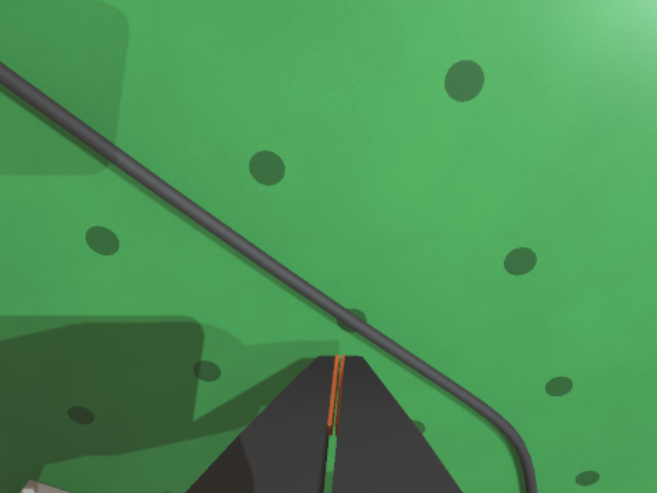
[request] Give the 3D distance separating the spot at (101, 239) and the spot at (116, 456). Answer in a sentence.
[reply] Measured point to point, the spot at (101, 239) and the spot at (116, 456) are 8.9cm apart.
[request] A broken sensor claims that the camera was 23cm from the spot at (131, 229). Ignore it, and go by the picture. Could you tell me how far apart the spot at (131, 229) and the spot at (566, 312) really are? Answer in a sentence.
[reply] A string stretched from the spot at (131, 229) to the spot at (566, 312) would measure 12.2cm.
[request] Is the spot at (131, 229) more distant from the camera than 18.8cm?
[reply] No
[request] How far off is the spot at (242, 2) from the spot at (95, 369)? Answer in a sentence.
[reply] The straight-line distance between the spot at (95, 369) and the spot at (242, 2) is 11.7cm.
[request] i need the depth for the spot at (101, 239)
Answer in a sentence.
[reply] Seen from the camera, the spot at (101, 239) lies at a depth of 12cm.
